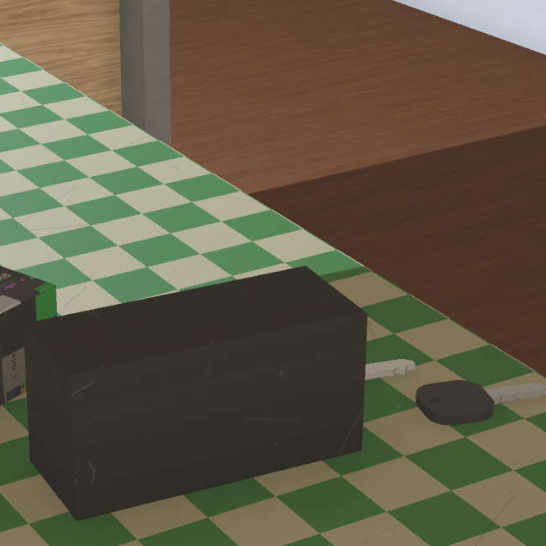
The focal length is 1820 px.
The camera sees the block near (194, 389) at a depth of 57 centimetres.
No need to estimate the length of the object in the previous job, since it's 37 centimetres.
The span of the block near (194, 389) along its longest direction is 11 centimetres.
